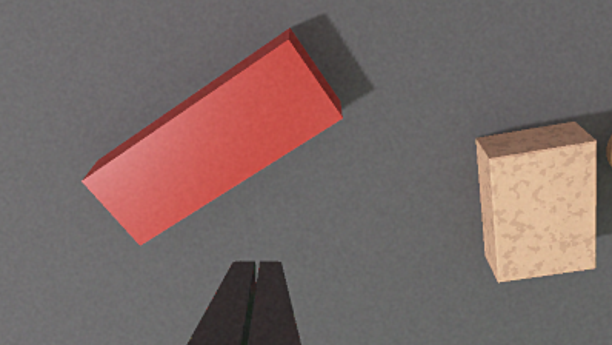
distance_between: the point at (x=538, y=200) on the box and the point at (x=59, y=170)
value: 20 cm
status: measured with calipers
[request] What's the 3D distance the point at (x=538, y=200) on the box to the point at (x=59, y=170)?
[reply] 20 cm
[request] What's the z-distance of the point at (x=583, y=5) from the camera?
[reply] 23.7 cm
